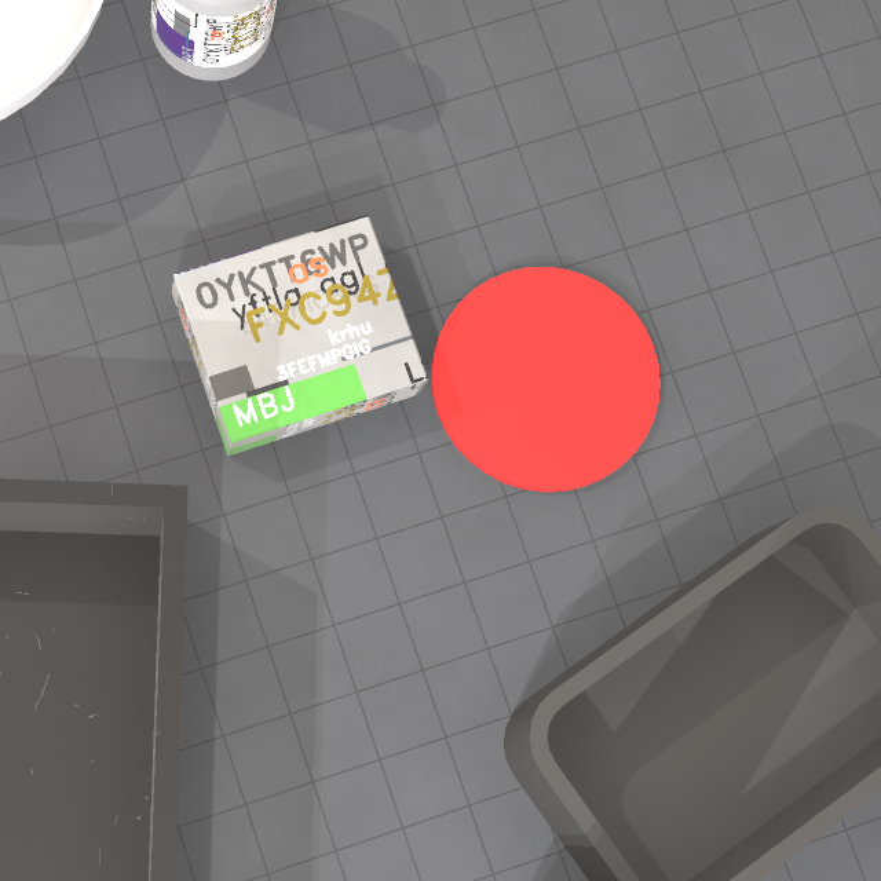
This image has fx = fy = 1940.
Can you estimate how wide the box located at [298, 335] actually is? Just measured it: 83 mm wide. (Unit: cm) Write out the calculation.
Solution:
True size = 8.3 cm (from the question)
So the width is 8.3 cm.
